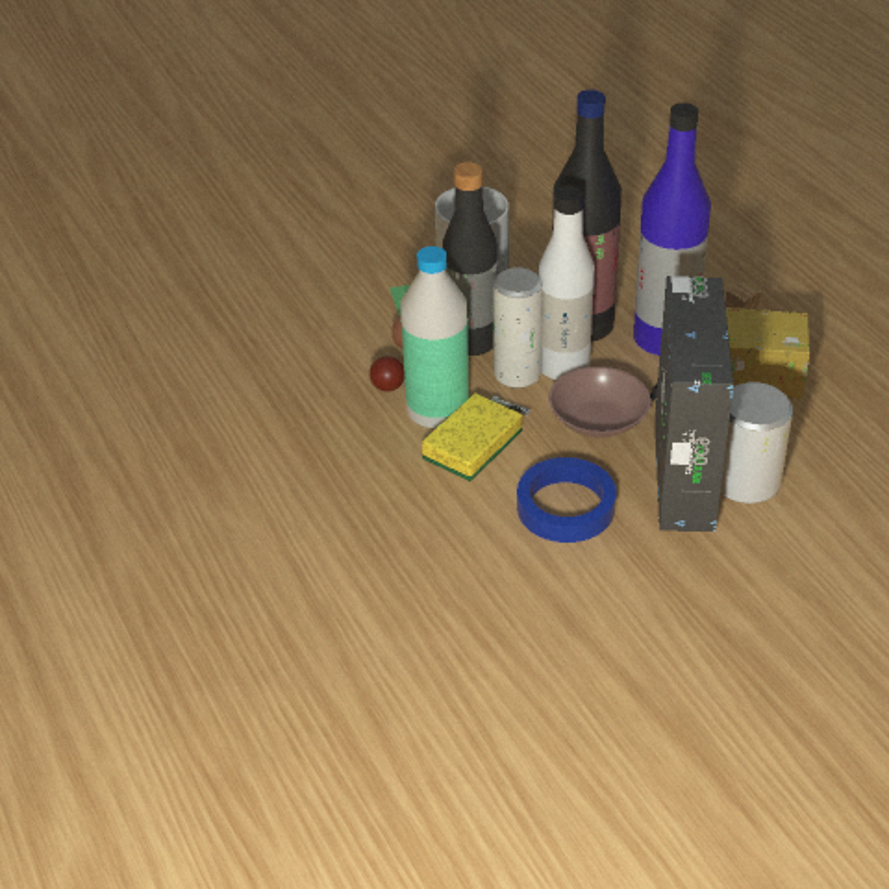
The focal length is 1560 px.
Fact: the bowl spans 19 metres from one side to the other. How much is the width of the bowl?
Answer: About 0.11 metres, going by the photo. Is 19 metres a typo?
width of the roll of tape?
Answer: 0.1 metres
